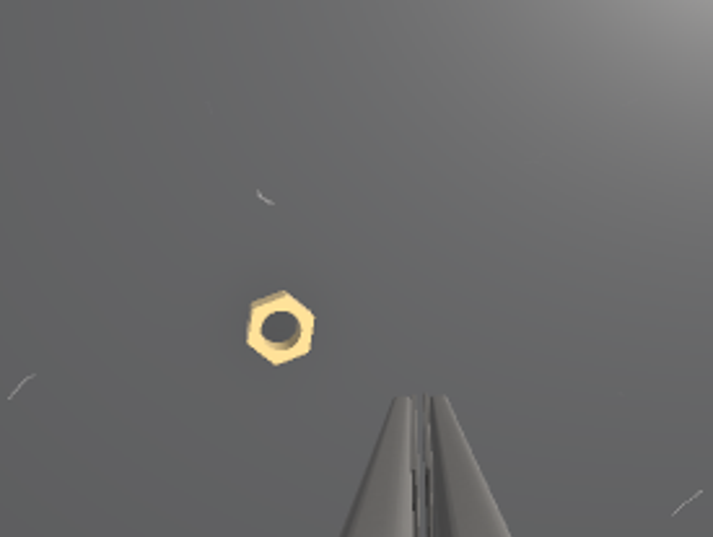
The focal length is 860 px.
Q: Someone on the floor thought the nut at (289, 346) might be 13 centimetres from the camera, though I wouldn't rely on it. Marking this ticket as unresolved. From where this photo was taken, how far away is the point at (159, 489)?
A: 18.4 centimetres
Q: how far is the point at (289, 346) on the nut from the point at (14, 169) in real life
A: 6.8 centimetres
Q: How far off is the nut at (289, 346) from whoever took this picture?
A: 17.9 centimetres
